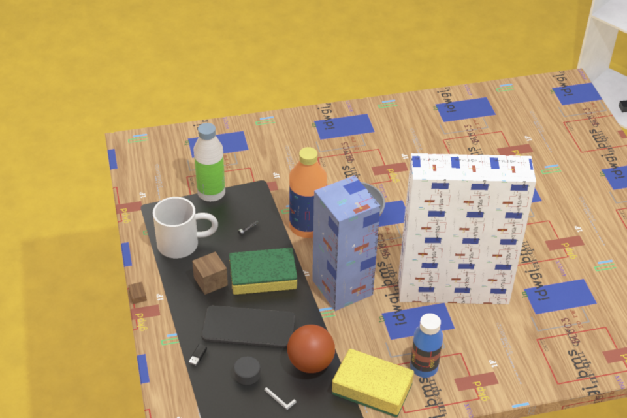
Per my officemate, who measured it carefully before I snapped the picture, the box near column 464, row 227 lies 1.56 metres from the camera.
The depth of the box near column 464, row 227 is 1.56 metres.
